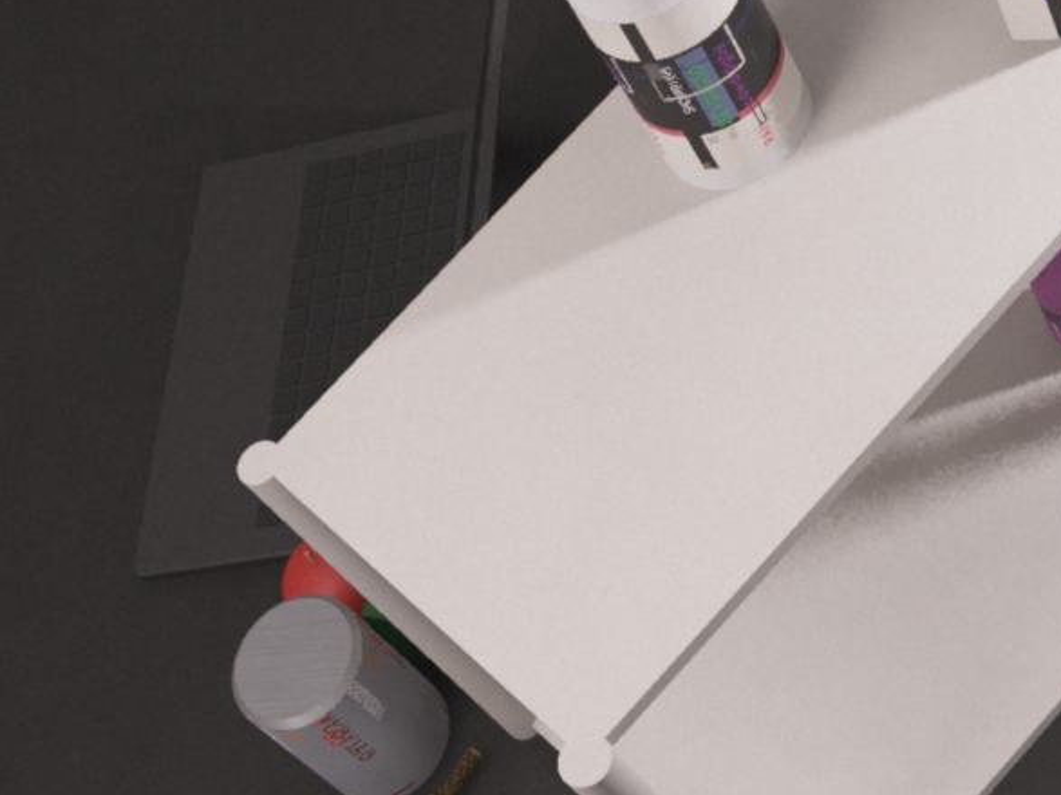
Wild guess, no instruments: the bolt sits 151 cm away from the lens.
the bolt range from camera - 117.5 cm.
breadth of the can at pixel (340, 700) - 7.1 cm.
